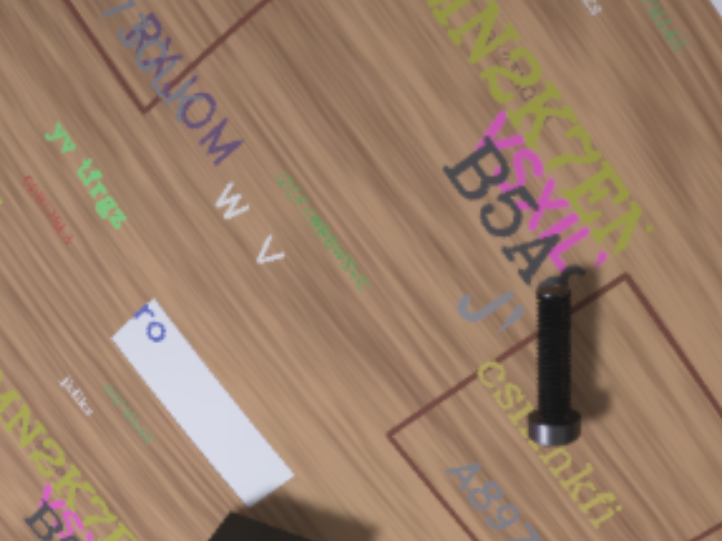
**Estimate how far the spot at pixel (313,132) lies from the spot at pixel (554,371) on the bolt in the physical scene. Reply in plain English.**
The 3D distance between the spot at pixel (554,371) on the bolt and the spot at pixel (313,132) comes to 0.097 m.

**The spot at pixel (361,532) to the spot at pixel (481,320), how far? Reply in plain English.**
The distance from the spot at pixel (361,532) to the spot at pixel (481,320) is 0.084 m.

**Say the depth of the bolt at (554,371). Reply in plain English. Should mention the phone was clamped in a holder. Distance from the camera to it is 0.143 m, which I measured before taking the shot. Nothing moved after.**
Along the camera's viewing axis, the bolt at (554,371) is 0.143 m out.

